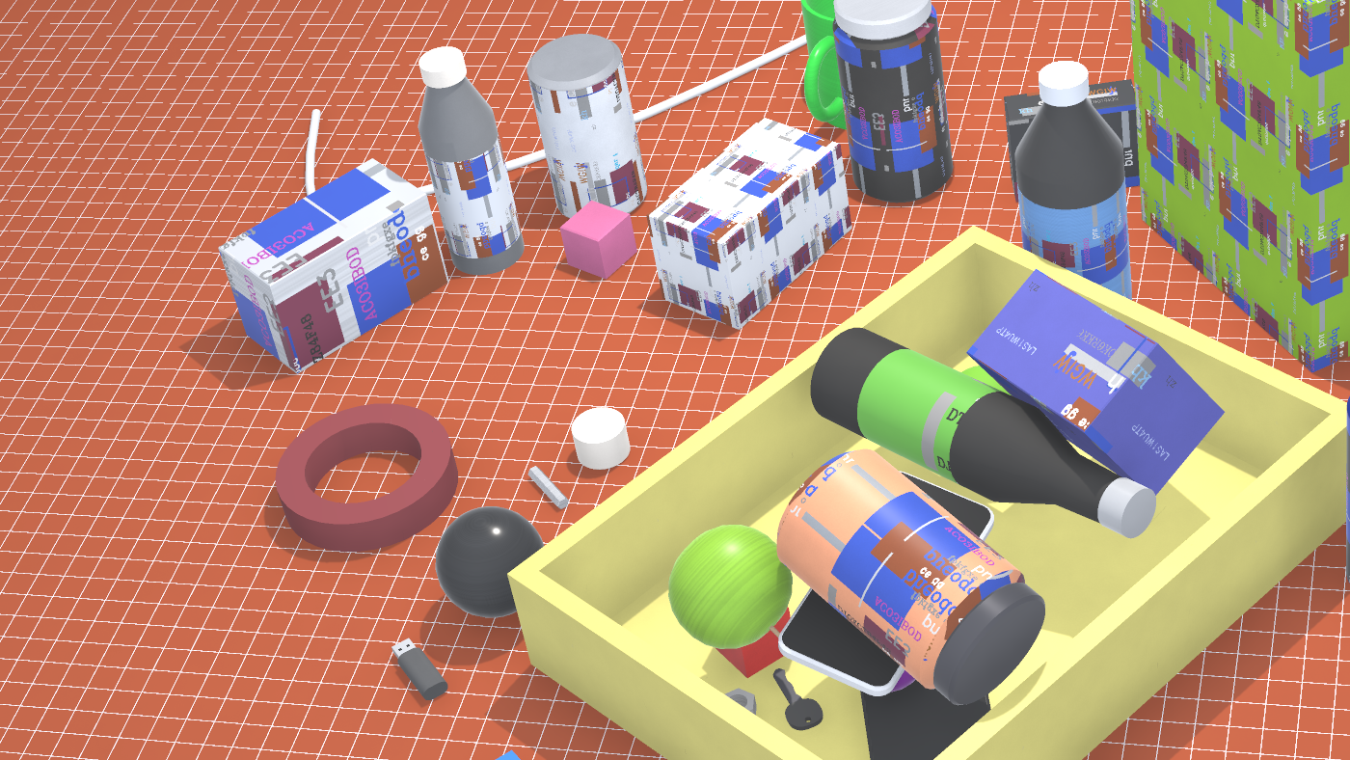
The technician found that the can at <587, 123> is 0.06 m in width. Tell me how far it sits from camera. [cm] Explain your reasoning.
Actual size: about 6.0 cm, as given
Opposite edges: (541, 135), (632, 117)
Size in the image = sqrt((632 - 541)^2 + (135 - 117)^2) = 93 px
Focal length: about 2790 px
Distance from the camera = focal length * actual size / size in the image = 2790 * 6.0 / 93 = 180.0 cm
